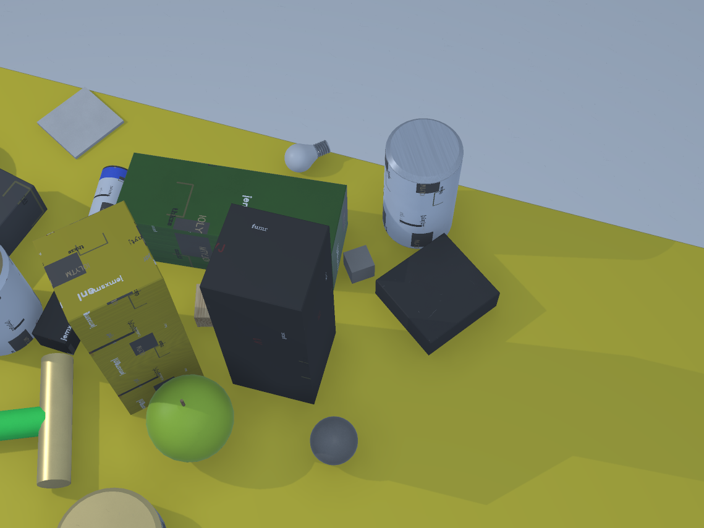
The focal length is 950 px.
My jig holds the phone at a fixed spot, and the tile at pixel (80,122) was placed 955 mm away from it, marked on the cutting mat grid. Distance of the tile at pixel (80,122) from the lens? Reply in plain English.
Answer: Seen from the camera, the tile at pixel (80,122) lies at a depth of 955 mm.
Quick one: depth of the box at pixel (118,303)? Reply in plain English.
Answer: The scene depth at the box at pixel (118,303) is 655 mm.
